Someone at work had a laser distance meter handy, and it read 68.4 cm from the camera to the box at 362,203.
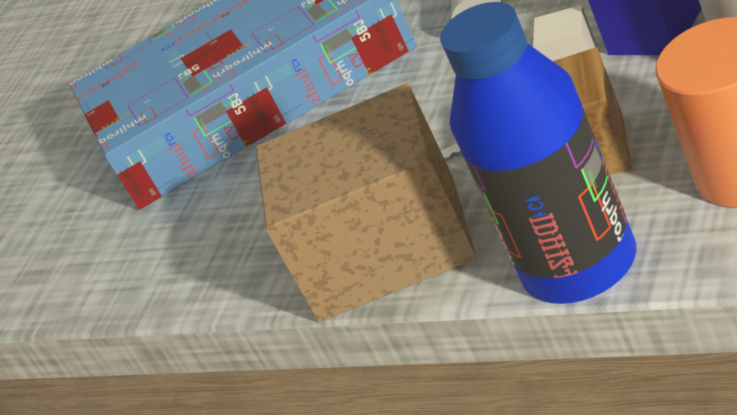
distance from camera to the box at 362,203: 68.4 cm.
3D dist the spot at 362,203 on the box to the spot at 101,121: 21.6 cm.
